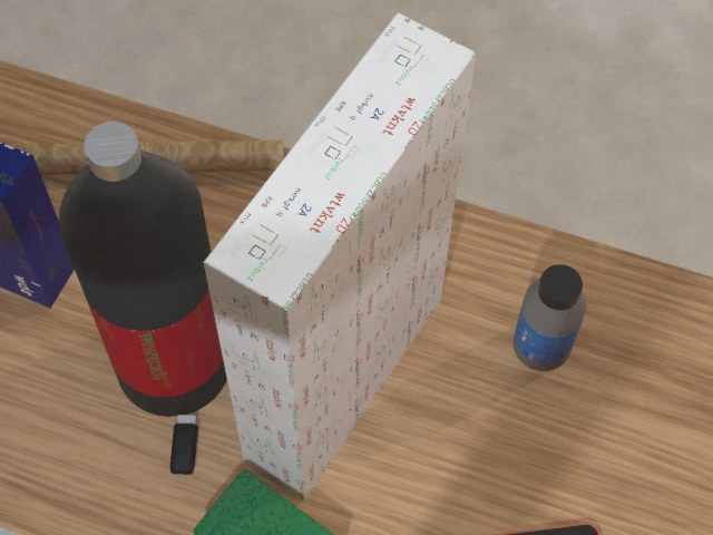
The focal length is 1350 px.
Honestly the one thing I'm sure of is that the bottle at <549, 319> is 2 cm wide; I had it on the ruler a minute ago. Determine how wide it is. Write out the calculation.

Actual size ~ 2.0 cm (your figure)
Answer: 2.0 cm
